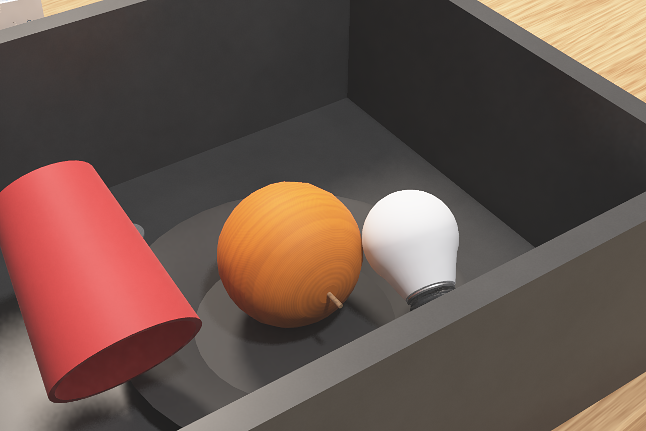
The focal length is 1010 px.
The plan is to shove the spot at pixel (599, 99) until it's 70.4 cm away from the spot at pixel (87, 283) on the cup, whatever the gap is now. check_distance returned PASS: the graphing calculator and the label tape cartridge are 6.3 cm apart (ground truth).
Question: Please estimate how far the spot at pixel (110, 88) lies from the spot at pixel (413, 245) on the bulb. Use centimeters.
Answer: 21.1 cm

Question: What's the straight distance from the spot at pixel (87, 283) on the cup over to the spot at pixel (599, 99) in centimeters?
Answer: 26.1 cm

